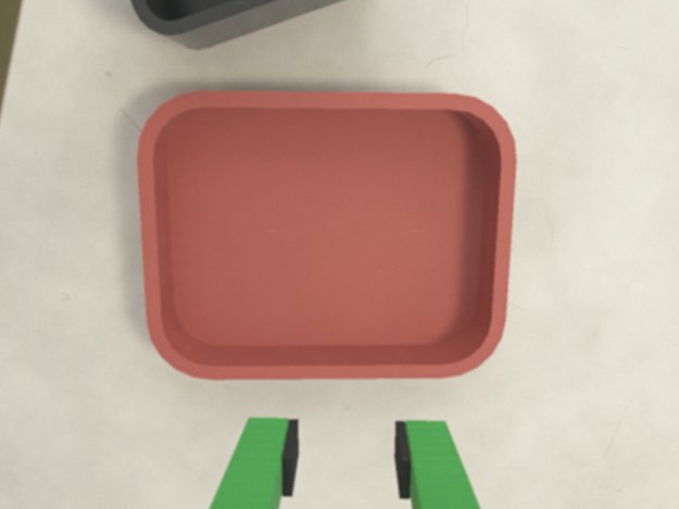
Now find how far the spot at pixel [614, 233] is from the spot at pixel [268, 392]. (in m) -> Around 0.22m
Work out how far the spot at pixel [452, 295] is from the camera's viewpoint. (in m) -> Around 0.37m
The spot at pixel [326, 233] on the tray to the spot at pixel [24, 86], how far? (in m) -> Around 0.17m
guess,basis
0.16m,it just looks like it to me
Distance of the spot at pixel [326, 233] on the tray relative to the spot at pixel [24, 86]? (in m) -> Around 0.17m
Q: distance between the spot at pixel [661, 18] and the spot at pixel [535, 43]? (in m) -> Around 0.07m
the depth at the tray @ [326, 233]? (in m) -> Around 0.36m
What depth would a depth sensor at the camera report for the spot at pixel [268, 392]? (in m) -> Around 0.39m
